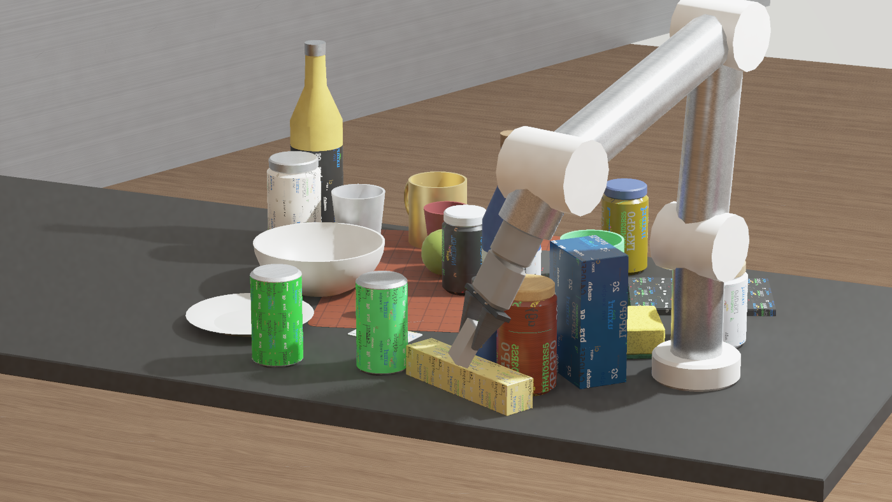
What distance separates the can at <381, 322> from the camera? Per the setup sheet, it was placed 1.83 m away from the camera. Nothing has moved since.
1.83 m.

